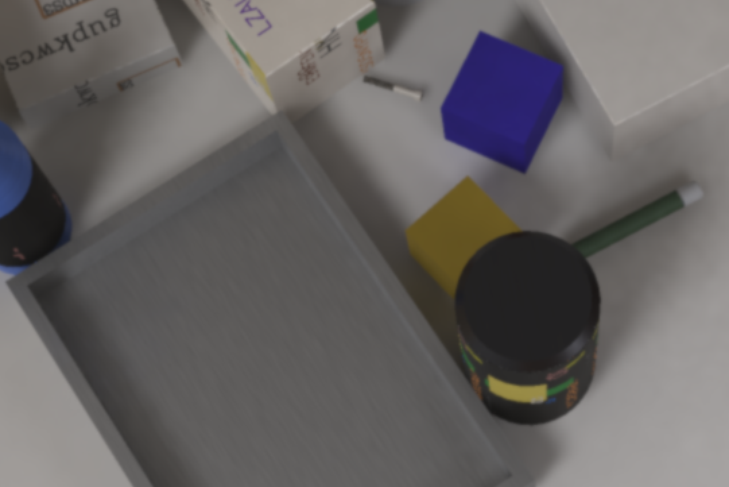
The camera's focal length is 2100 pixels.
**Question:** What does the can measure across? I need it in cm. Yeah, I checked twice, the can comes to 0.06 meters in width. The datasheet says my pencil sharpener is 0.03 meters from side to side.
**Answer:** 6 centimeters.

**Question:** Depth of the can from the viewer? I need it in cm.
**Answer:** 90.9 centimeters.

